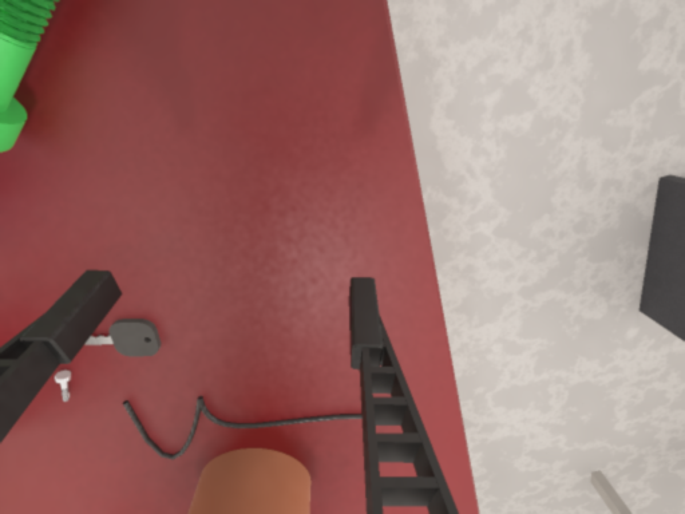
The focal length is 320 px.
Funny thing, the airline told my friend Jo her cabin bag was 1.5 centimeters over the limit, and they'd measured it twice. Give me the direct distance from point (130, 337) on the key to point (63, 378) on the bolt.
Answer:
5.2 centimeters
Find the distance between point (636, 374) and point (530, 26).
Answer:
159.8 centimeters
